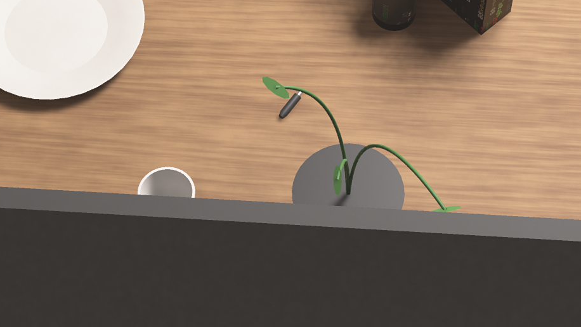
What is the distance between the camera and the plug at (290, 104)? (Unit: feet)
Depth: 6.6 feet.
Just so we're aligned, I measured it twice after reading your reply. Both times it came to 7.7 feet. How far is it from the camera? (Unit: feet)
Depth: 7.7 feet.
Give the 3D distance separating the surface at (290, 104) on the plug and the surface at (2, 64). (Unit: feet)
It comes to 1.5 feet.
